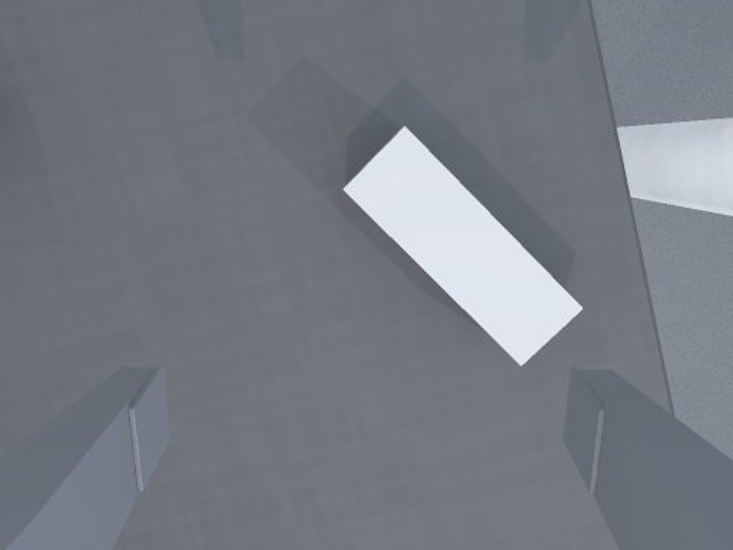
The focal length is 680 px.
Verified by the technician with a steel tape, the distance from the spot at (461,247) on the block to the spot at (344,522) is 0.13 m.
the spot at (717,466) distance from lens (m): 0.105
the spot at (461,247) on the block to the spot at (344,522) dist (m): 0.13
